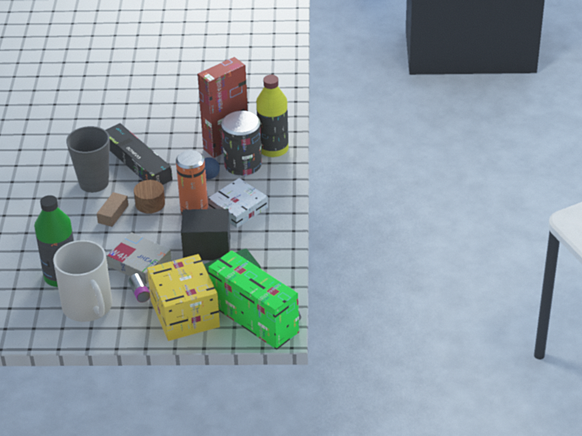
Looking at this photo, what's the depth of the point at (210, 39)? 3.2 m.
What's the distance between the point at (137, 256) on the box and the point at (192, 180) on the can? 0.2 m.
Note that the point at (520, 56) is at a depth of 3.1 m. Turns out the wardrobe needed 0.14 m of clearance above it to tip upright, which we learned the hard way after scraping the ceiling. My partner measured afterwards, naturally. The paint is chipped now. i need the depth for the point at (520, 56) 3.1 m.
